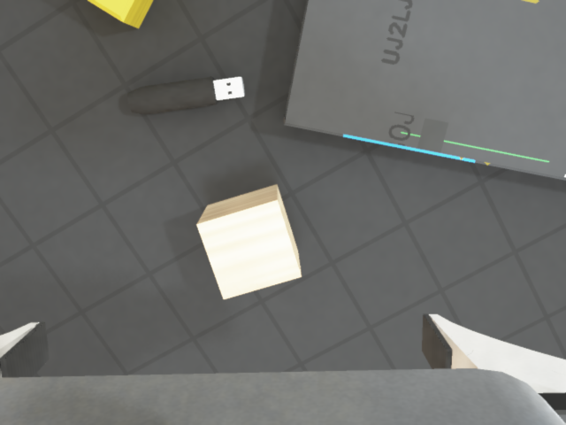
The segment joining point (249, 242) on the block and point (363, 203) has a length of 6 centimetres.
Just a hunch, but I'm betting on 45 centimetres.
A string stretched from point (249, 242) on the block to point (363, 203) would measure 6 centimetres.
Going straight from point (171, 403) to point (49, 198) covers 19 centimetres.
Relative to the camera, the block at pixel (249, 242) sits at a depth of 21 centimetres.
